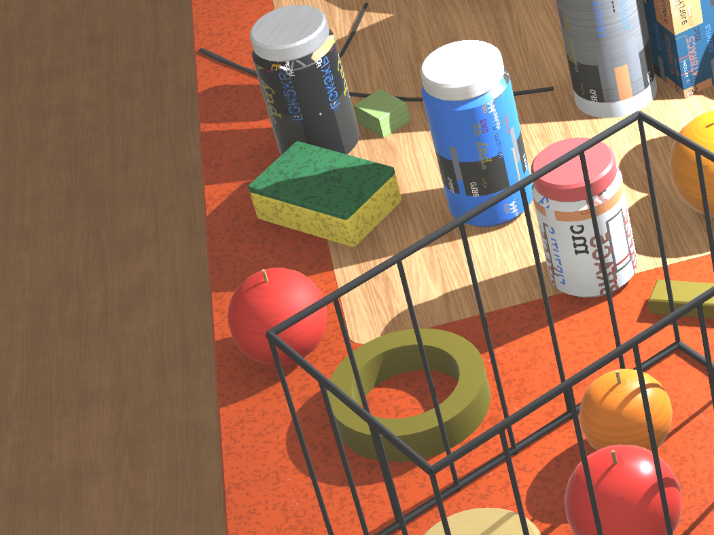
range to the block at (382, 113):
1.88 m
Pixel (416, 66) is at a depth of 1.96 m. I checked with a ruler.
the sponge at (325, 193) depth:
1.79 m
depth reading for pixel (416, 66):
1.96 m
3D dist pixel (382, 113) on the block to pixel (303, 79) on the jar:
0.09 m
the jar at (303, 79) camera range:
1.82 m
